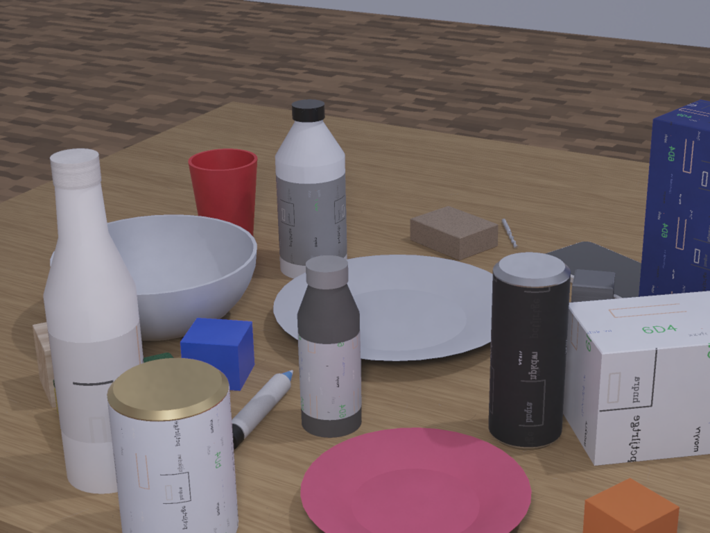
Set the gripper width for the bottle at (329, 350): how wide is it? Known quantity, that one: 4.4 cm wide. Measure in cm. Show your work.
Actual size ≈ 4.4 cm (as stated)
Answer: 4.4 cm
